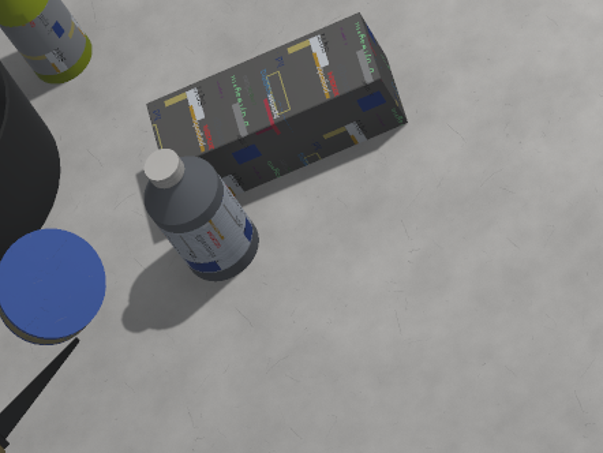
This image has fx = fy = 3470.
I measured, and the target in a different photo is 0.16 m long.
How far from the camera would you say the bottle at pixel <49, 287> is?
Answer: About 2.4 m
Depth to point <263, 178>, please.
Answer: About 2.92 m
